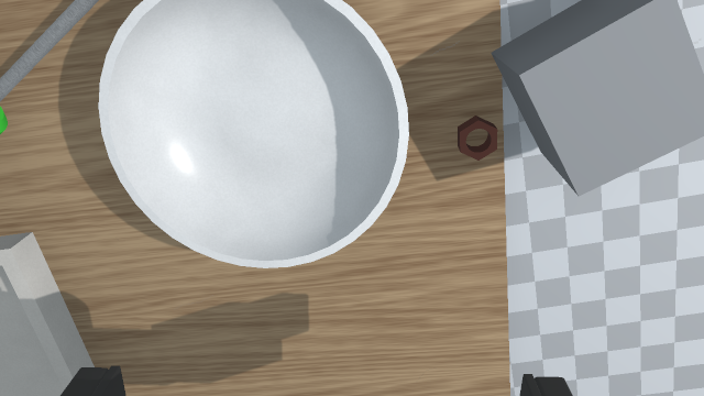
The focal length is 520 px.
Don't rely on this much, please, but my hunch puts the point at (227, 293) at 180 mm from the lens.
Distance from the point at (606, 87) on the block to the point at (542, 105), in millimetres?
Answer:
17
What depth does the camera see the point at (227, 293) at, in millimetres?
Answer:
223
